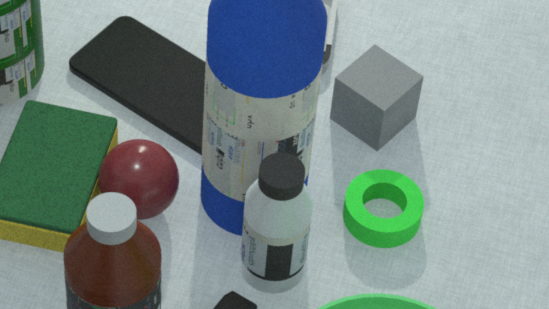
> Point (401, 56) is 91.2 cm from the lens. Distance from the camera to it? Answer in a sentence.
That's 91.2 cm.
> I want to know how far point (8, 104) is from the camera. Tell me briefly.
87.3 cm from the camera.
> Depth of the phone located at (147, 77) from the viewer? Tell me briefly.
88.3 cm from the camera.
